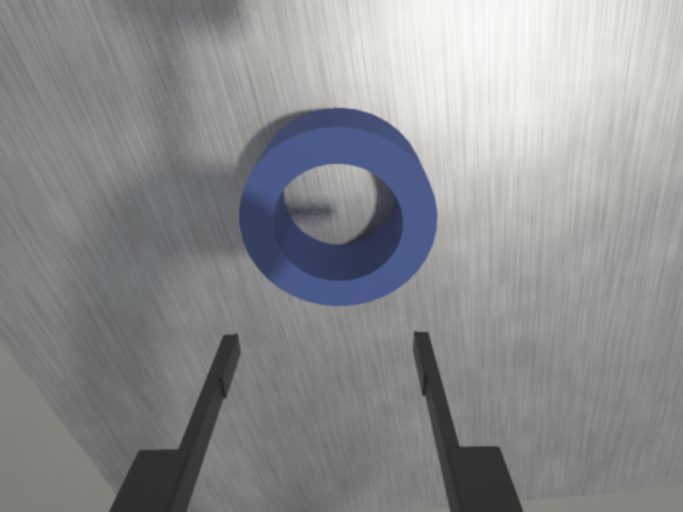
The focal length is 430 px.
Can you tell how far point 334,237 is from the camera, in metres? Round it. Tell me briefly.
It's roughly 0.31 m from the lens.
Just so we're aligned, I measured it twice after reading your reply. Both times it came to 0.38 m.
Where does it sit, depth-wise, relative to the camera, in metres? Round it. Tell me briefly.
Depth: 0.38 m.
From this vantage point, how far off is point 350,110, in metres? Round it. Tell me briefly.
The depth is 0.32 m.
